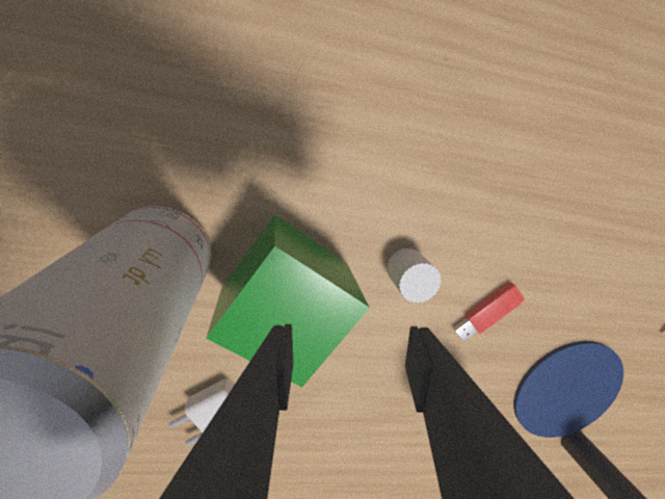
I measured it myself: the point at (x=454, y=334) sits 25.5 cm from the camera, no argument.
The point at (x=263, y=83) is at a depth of 18.1 cm.
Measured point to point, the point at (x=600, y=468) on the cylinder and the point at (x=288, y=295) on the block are 29.7 cm apart.
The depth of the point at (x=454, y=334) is 25.5 cm.
